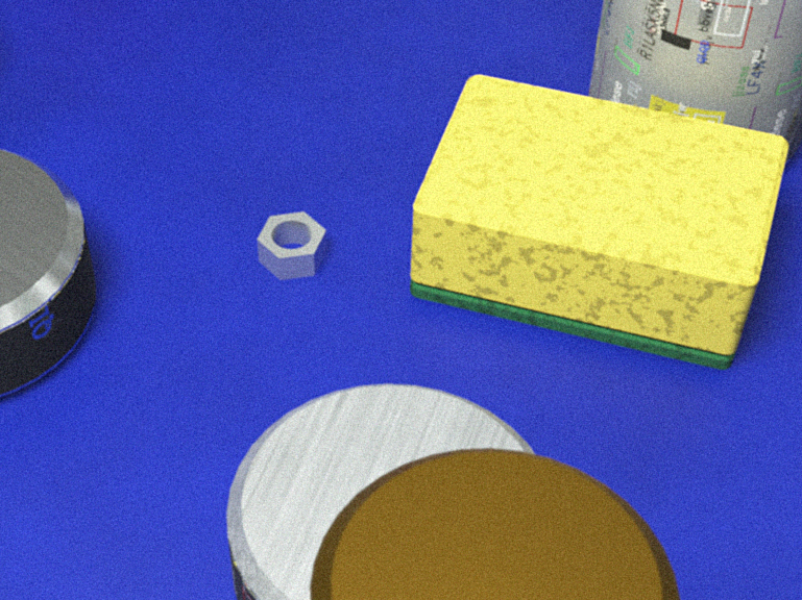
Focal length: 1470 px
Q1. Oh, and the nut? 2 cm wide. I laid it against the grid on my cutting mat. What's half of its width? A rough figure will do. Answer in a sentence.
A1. That would be 1 cm.

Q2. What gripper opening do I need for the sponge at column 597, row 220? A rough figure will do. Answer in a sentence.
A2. In reality, the sponge at column 597, row 220 is 9 cm wide.

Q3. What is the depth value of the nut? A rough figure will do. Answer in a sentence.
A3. The nut has a depth from the camera of 44 cm.

